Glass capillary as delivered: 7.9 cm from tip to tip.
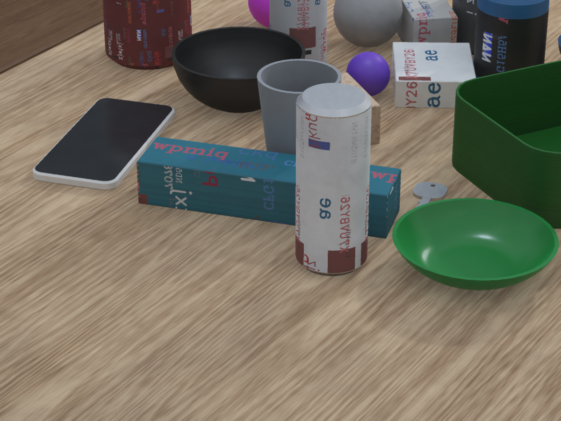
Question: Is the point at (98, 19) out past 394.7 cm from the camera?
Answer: nope

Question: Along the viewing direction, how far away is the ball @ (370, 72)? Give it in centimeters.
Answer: Looks like 141.3 cm.

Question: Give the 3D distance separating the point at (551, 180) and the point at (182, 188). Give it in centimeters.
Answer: Straight line: 28.4 cm.

